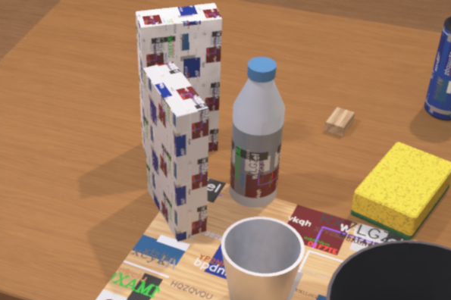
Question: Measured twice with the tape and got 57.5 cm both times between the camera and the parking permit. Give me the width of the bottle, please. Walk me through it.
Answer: Distance from the camera ≈ 85.3 cm
Edges: (231, 130), (282, 133)
Apparent size = √((282 - 231)² + (133 - 130)²) = 51 px
Focal length ≈ 770 px
True size = distance from the camera · apparent size / focal length = 85.3 · 51 / 770 = 5.6 cm
